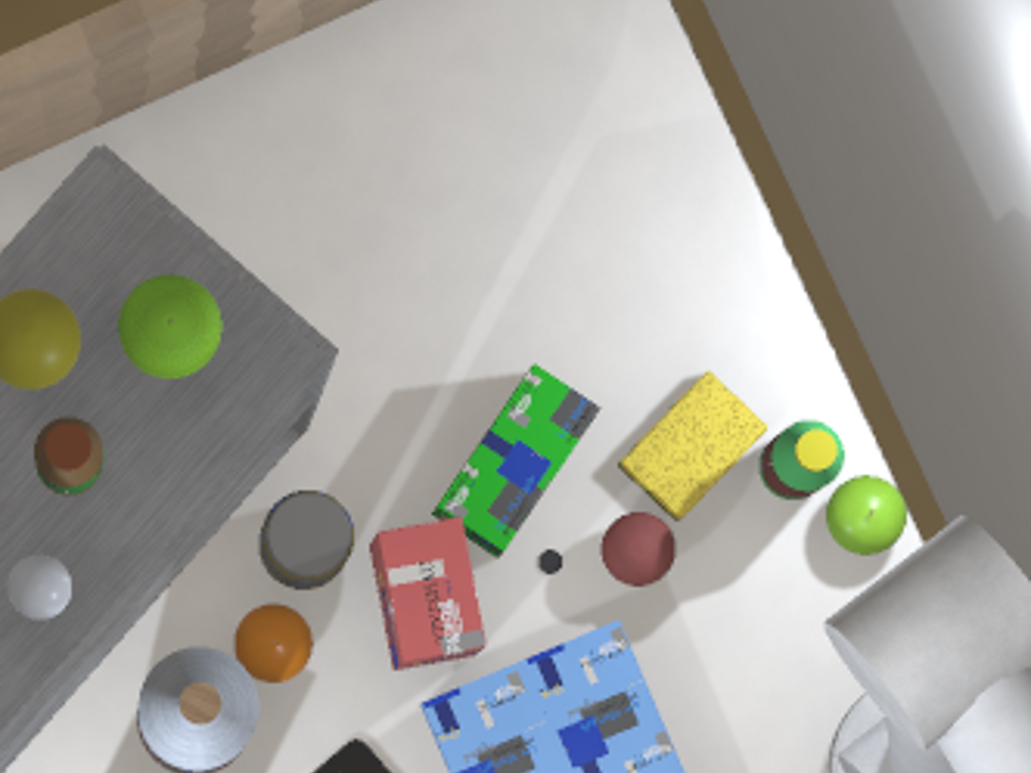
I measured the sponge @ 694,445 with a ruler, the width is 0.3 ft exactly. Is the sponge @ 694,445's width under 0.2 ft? No.
